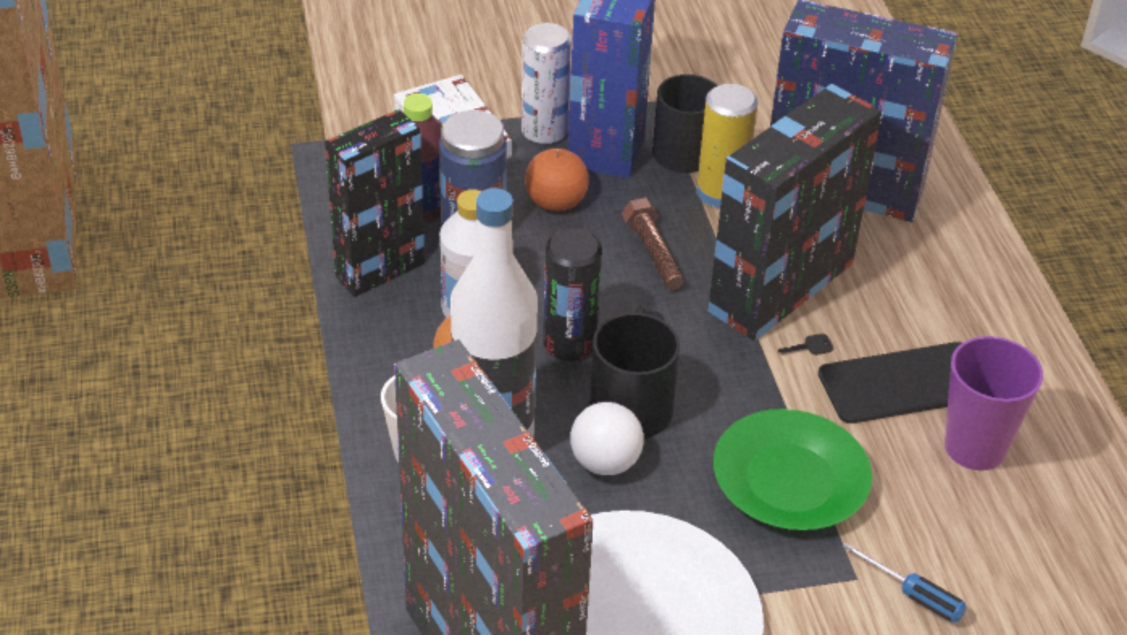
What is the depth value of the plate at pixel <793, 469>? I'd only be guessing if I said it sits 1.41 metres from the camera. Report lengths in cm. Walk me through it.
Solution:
Physical span ≈ 14.3 cm
Edges: (714, 469), (871, 469)
Span in pixels = 871 − 714 = 157 px
Focal length ≈ 1790 px
Distance = focal length × physical span ÷ span in pixels = 1790 × 14.3 ÷ 157 = 163.0 cm
